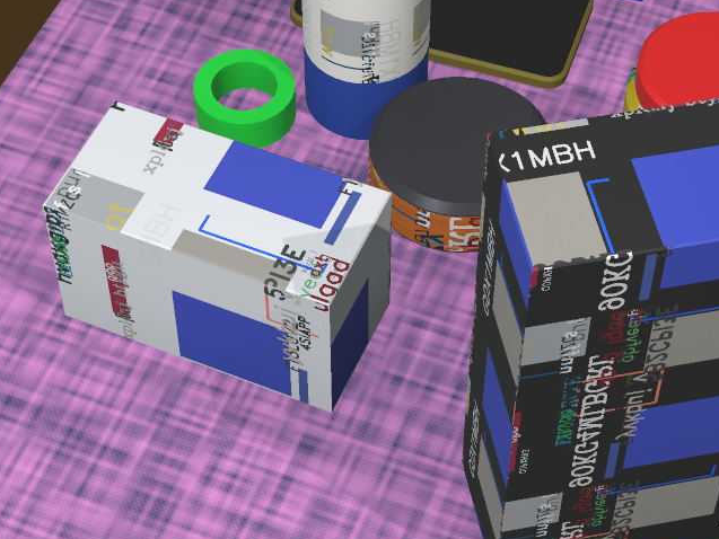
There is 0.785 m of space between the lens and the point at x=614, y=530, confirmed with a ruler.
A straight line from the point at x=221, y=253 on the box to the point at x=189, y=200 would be 0.032 m long.
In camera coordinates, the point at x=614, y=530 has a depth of 0.785 m.
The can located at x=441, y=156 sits 0.899 m from the camera.
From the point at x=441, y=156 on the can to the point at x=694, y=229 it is 0.272 m.
